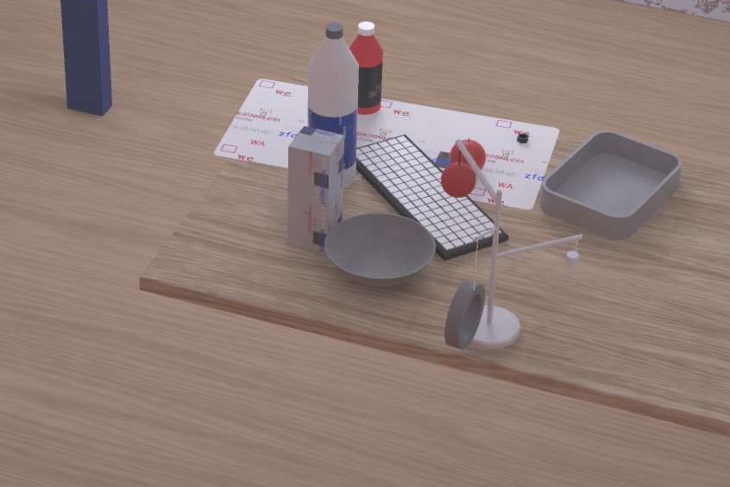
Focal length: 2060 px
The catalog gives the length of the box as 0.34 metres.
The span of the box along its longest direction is 0.34 metres.
